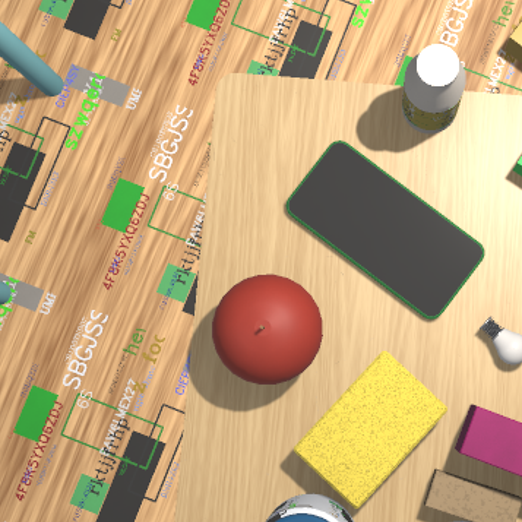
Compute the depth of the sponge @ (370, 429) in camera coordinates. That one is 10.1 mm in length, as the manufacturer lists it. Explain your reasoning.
10.1 mm can't be right, so I'll go by the picture.
Real size: about 10.1 cm
Endpoints: (325, 478), (416, 379)
Apparent size = sqrt((416 - 325)^2 + (478 - 379)^2) = 134 px
Focal length: about 1210 px
Depth = focal length * real size / apparent size = 1210 * 10.1 / 134 = 91.2 cm
